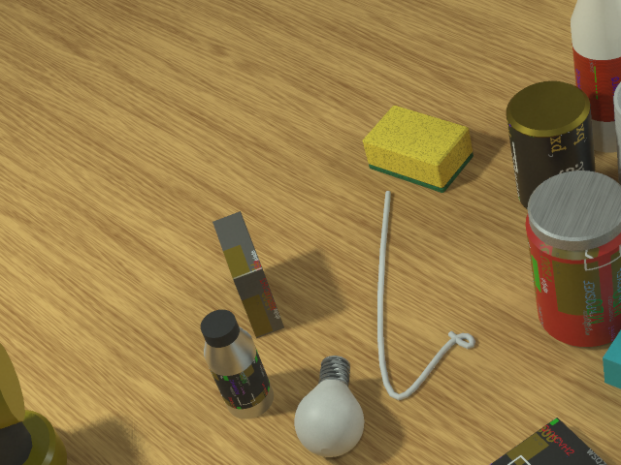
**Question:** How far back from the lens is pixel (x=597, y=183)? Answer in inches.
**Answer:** Approximately 39.1 inches

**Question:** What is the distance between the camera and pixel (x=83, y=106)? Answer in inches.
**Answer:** Approximately 56.9 inches

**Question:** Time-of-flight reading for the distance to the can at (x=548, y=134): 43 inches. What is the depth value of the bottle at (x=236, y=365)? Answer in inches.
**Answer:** Approximately 40.7 inches

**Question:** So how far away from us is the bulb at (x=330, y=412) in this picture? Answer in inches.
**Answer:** Approximately 39.5 inches

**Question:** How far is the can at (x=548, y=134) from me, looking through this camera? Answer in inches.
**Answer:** 43 inches

